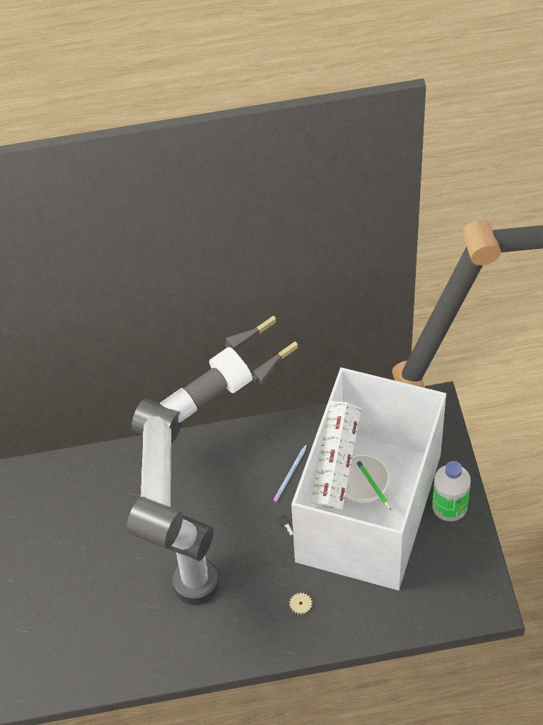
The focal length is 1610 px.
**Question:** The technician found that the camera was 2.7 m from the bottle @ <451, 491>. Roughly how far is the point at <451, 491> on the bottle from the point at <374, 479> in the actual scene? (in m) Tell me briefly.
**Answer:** 0.17 m

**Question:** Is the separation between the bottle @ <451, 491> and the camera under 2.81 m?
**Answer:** Yes.

